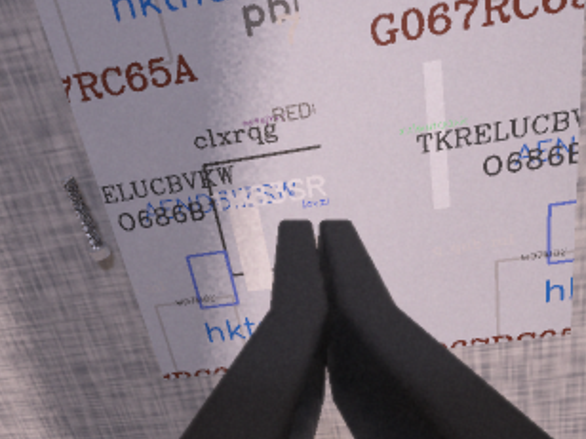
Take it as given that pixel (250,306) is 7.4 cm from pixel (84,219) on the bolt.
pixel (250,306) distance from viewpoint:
23.1 cm
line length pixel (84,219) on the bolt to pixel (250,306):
7.4 cm
